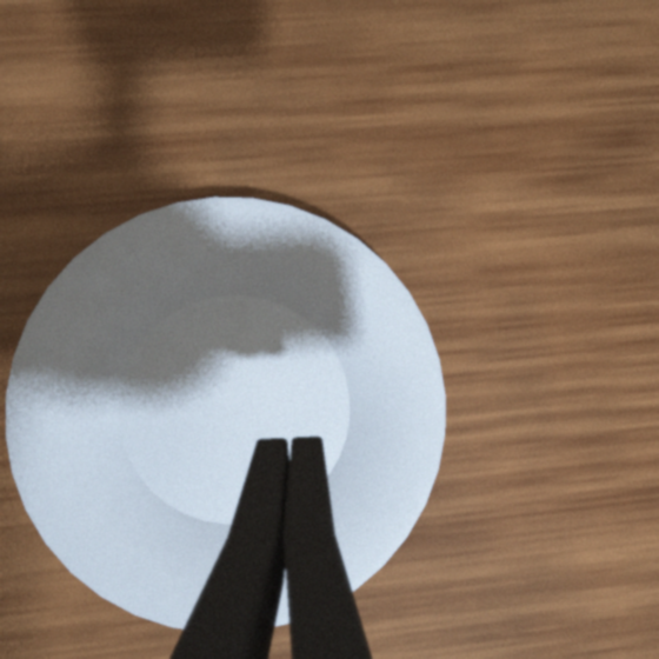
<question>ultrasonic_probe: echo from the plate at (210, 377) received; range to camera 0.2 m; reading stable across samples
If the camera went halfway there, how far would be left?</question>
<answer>0.1 m</answer>
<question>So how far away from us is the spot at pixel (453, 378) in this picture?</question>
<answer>about 0.211 m</answer>
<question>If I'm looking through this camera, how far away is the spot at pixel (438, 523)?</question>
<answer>about 0.211 m</answer>
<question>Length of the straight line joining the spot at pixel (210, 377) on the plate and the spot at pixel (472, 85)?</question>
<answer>about 0.182 m</answer>
